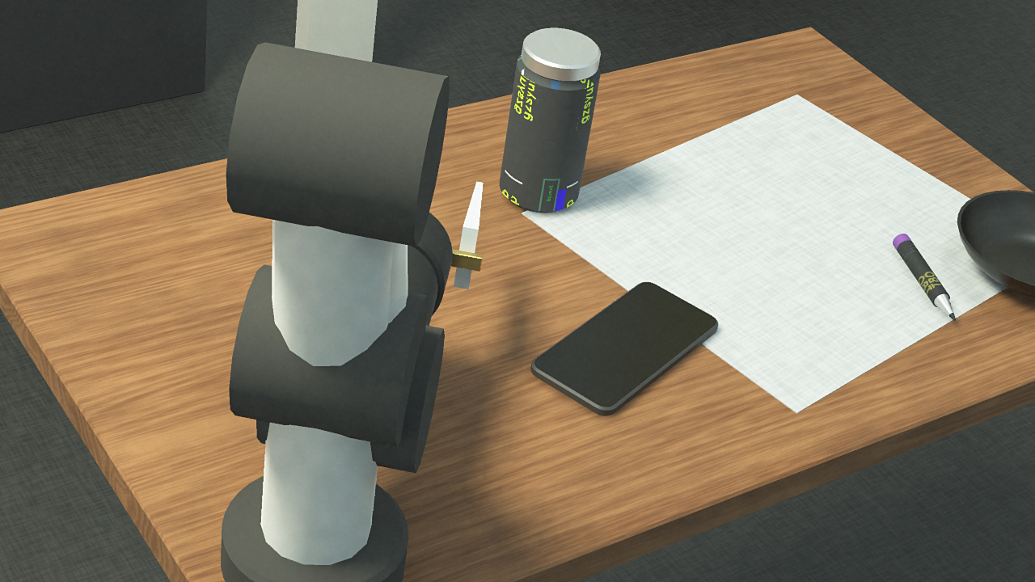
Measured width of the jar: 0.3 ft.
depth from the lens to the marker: 6.7 ft
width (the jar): 0.3 ft
